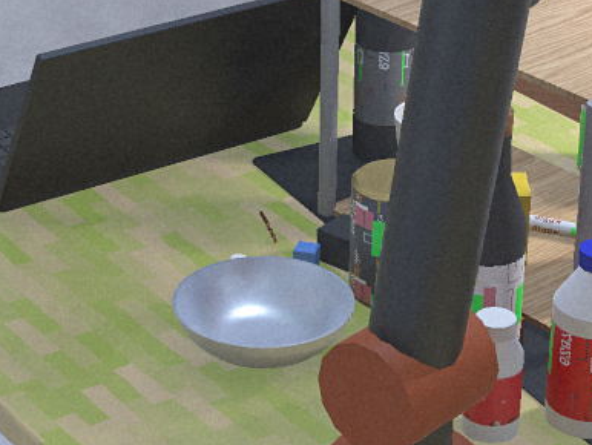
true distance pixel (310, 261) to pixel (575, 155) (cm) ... 35
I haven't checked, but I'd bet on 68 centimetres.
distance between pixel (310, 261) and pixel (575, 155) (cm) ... 35
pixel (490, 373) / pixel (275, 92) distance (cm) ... 59
